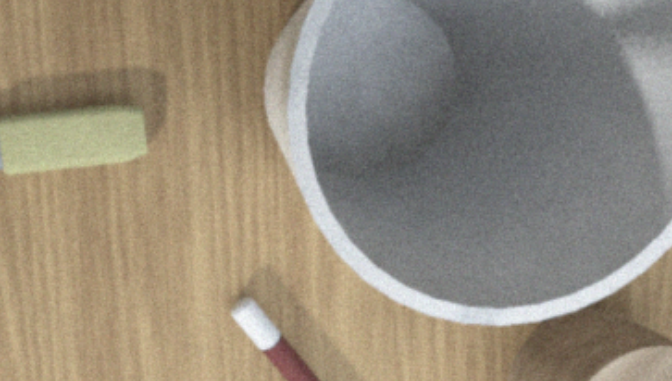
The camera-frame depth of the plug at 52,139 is 225 mm.
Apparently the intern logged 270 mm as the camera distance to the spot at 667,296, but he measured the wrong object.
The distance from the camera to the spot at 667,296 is 281 mm.
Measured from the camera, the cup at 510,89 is 229 mm away.
